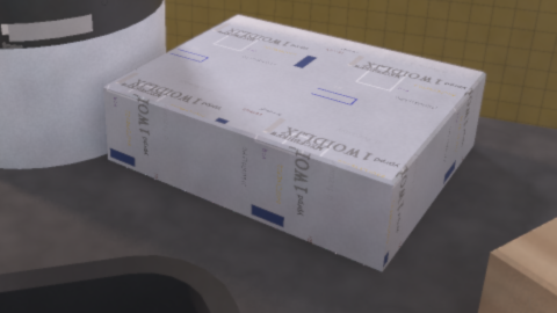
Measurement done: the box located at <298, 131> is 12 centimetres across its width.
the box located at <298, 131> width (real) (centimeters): 12
